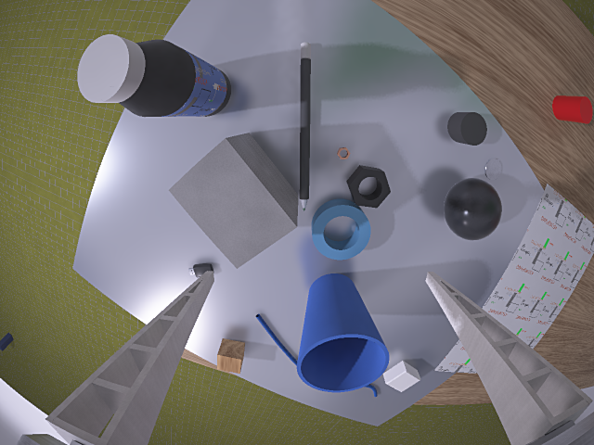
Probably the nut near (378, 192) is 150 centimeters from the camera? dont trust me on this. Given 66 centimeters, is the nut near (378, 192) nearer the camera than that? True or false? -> True.
